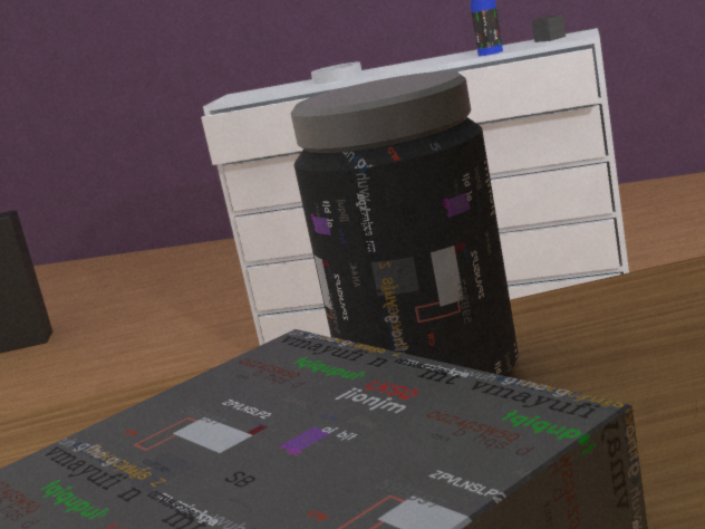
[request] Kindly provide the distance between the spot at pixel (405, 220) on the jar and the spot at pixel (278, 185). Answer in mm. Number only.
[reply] 1846
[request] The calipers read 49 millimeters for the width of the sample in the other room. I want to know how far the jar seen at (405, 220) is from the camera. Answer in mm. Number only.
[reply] 330
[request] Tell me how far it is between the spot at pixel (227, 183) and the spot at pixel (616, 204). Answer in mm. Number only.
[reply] 821
